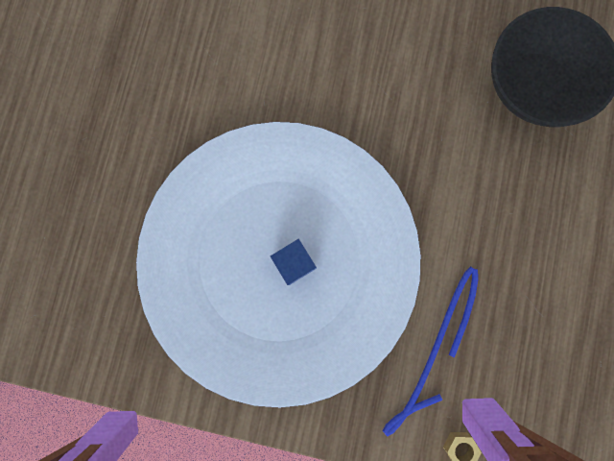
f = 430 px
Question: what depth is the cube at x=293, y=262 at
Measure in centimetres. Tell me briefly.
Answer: It's about 37.9 cm away.

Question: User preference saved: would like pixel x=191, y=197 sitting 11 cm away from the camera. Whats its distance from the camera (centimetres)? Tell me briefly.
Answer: The camera is 41.2 cm from pixel x=191, y=197.

